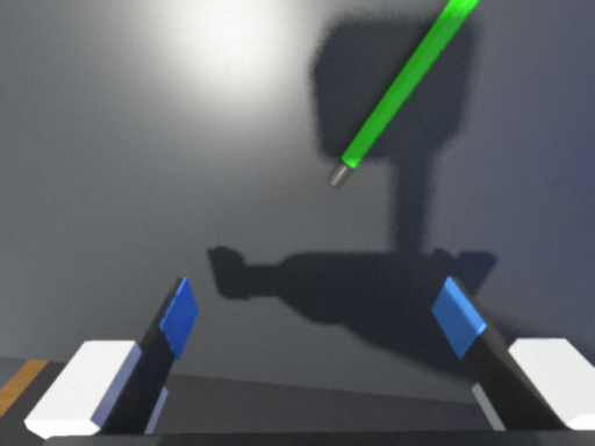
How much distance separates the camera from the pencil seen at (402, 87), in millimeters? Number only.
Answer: 78
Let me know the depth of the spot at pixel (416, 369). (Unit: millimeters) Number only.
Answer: 194
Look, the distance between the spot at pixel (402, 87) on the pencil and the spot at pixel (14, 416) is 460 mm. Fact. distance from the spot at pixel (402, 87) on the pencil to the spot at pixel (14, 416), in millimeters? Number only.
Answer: 460
